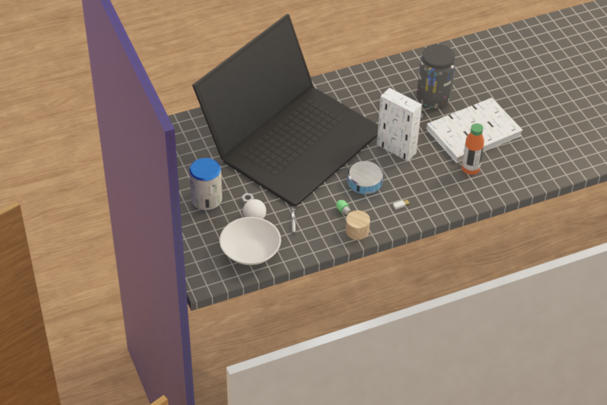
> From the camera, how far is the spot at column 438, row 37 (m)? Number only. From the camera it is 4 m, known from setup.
4
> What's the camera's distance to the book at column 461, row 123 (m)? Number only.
2.7
